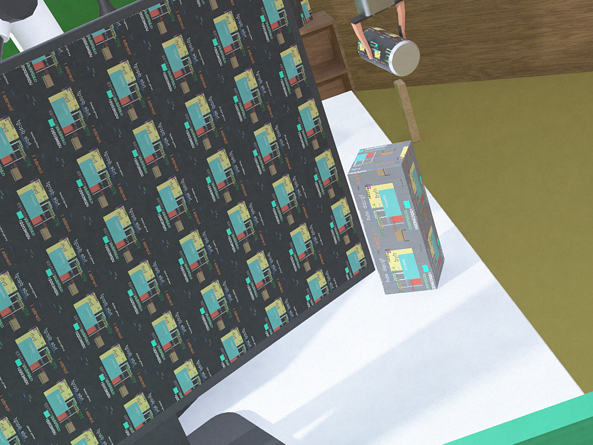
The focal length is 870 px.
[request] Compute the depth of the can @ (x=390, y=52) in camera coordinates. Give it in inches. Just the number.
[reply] 61.8
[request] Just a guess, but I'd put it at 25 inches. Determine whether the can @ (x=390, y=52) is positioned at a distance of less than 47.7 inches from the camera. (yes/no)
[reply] no
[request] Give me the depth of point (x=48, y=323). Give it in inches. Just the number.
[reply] 30.9
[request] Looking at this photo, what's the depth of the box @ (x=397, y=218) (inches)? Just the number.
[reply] 42.9
